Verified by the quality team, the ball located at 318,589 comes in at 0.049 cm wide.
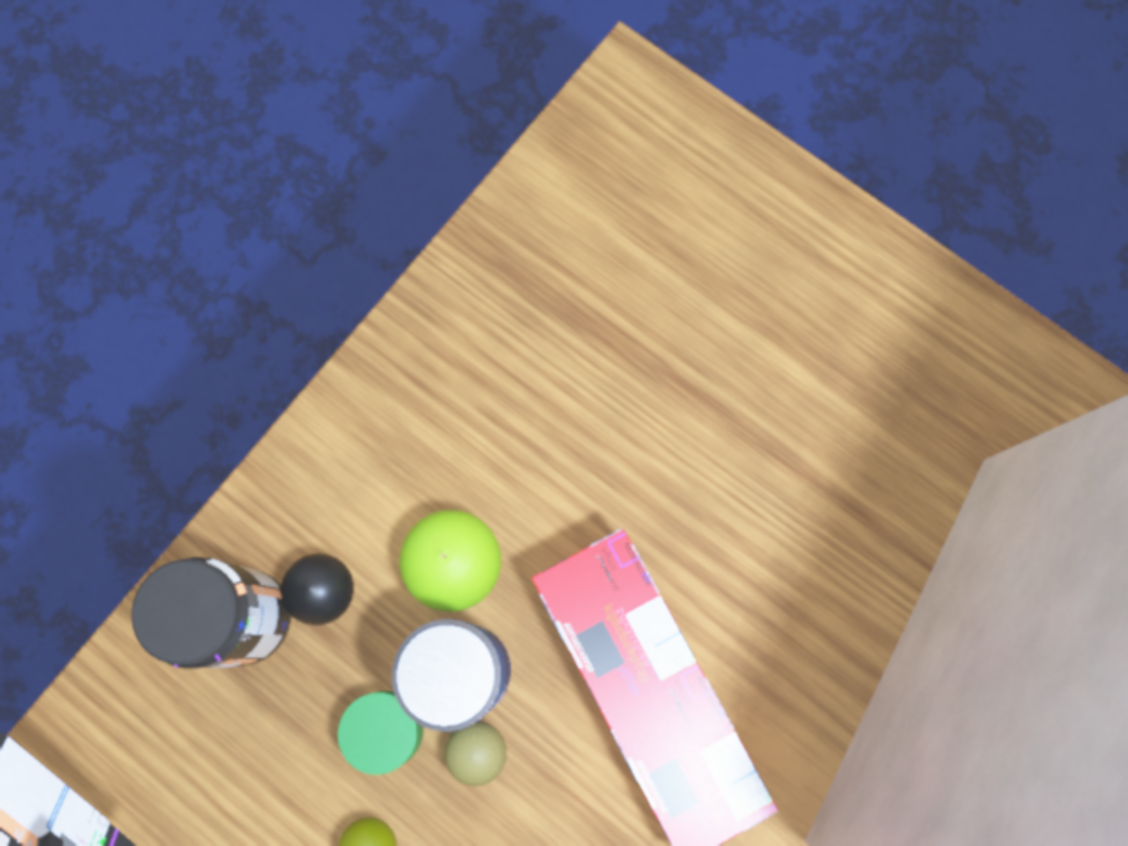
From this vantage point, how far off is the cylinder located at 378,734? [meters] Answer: Approximately 0.712 meters
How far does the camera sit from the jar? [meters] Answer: Approximately 0.638 meters
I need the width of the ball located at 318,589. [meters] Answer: Roughly 0.049 meters. The 0.049 cm figure must have the wrong number or unit.
